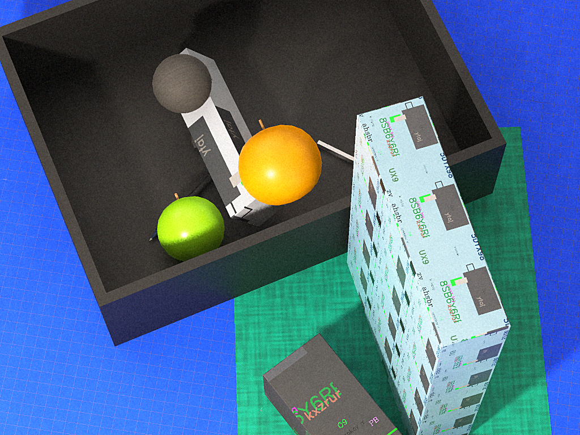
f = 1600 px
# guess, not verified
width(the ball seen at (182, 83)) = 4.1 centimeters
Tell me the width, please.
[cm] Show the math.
Depth ~ 152.4 cm
Endpoints: (152, 83), (211, 83)
Size in the image = 211 - 152 = 59 px
True size = depth * size in the image / focal length = 152.4 * 59 / 1600 = 5.6 cm
